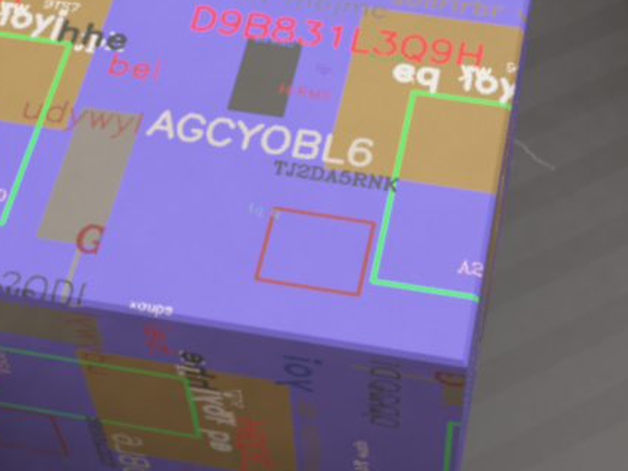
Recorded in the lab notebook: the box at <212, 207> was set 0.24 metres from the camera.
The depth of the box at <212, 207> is 0.24 metres.
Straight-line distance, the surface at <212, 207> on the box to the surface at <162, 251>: 0.011 metres.
